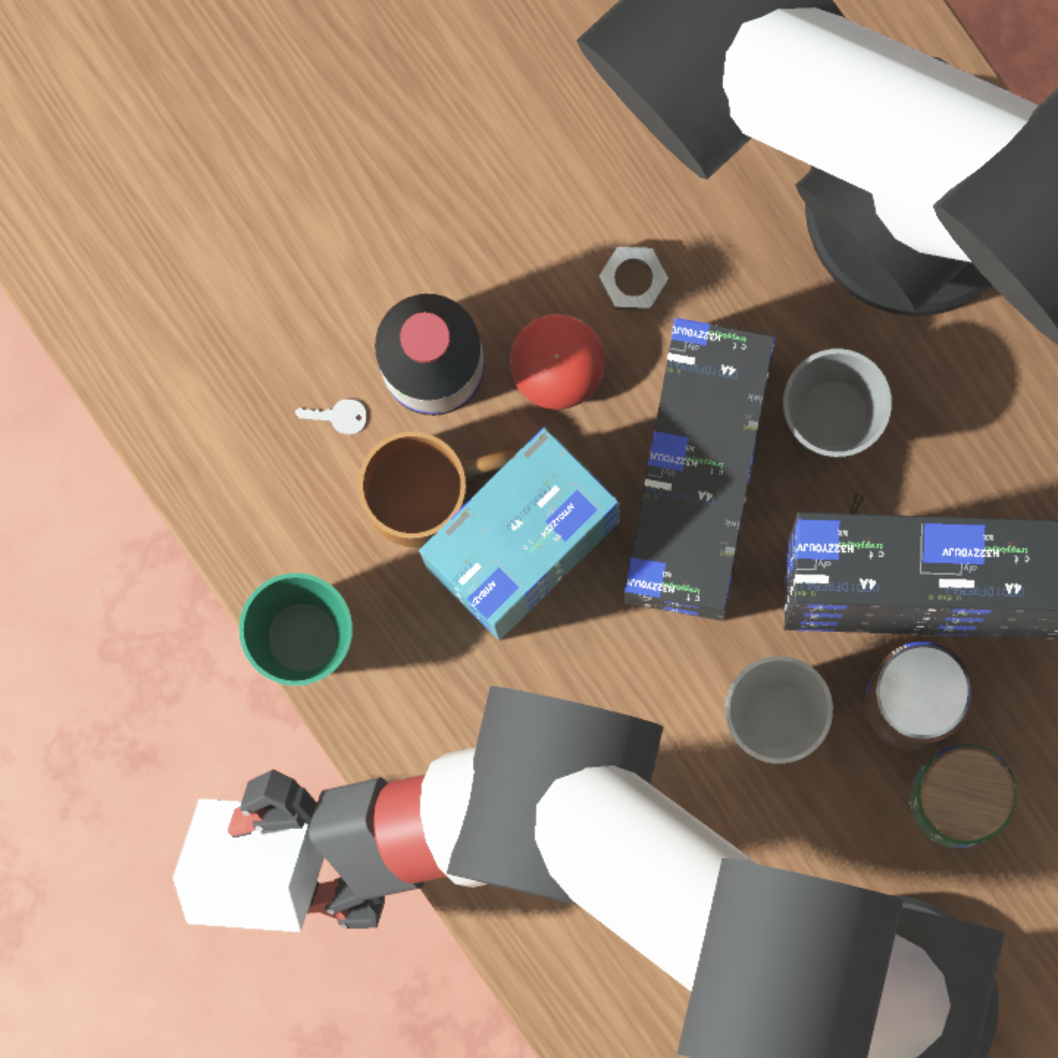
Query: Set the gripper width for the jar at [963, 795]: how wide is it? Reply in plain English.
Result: 0.07 m, roughly.
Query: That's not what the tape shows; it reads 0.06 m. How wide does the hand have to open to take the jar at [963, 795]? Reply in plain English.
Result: Using the given value, 0.06 m.
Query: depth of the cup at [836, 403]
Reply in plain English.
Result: It's 3.81 m away.
